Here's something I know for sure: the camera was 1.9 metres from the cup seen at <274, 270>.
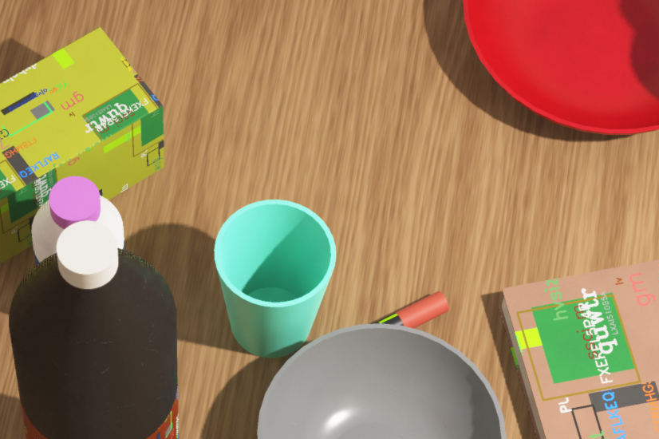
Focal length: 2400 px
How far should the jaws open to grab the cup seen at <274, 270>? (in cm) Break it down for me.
Distance from the camera: about 190.0 cm (from the question)
Edges: (223, 290), (334, 263)
Span in the image = sqrt((334 - 223)^2 + (290 - 263)^2) = 114 px
Actual span = distance from the camera * span in the image / focal length = 190.0 * 114 / 2400 = 9.0 cm
